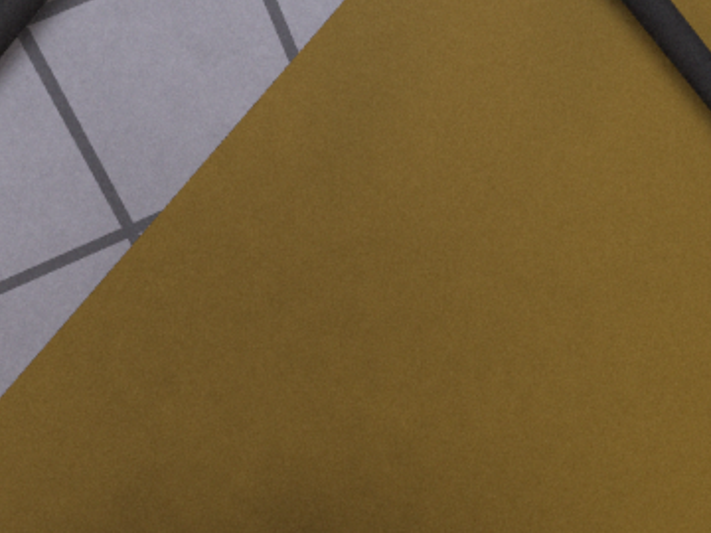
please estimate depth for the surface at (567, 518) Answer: 6 in.
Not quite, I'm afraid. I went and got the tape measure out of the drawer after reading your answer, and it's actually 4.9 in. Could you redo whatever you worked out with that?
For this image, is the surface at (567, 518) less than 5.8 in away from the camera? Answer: Yes.
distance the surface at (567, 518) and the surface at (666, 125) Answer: 2 in.
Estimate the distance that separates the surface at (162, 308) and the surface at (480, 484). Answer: 1.7 in.
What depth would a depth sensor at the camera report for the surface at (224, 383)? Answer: 4.3 in.
